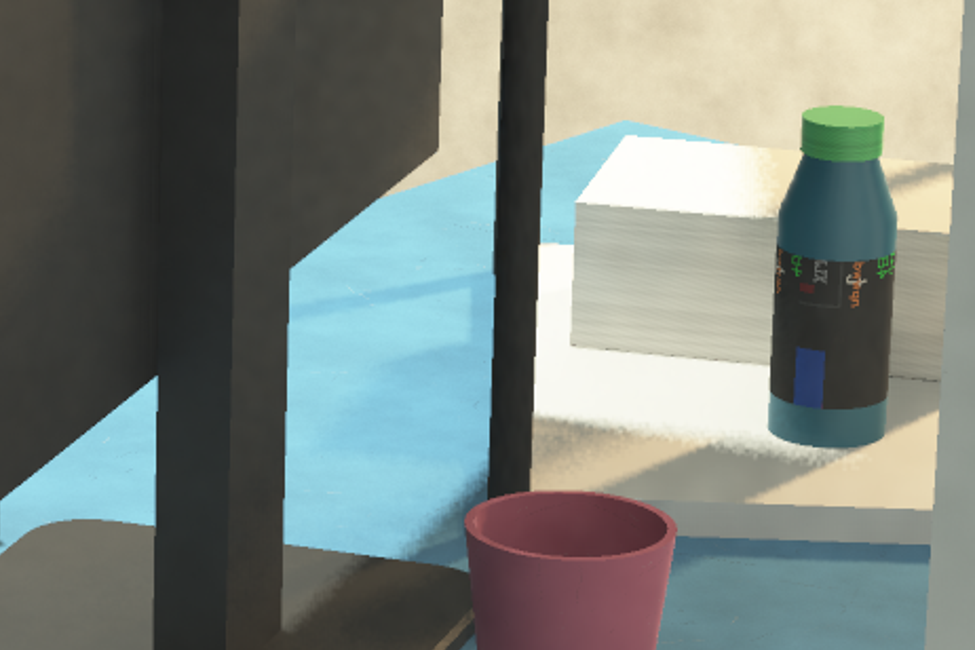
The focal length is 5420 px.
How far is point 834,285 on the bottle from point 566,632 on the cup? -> 33 centimetres.
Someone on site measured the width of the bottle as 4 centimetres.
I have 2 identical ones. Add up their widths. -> 8 centimetres.
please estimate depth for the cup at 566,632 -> 156 centimetres.
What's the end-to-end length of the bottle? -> 12 centimetres.
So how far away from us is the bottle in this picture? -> 183 centimetres.
